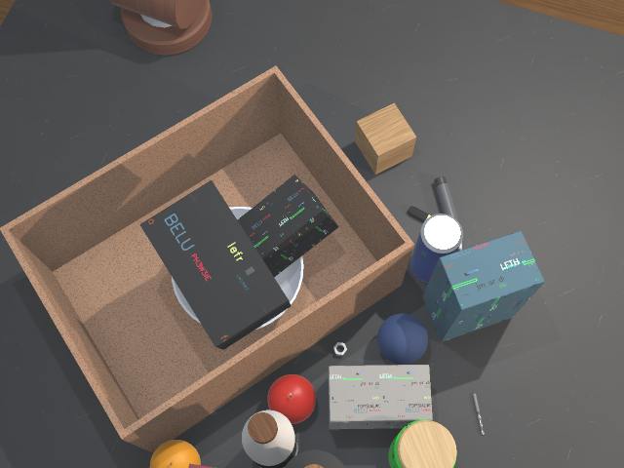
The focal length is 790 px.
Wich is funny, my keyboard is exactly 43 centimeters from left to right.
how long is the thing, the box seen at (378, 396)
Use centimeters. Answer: My estimate is 12.4 cm.
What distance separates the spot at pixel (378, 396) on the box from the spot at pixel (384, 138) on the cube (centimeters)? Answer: I get 36.2 cm.
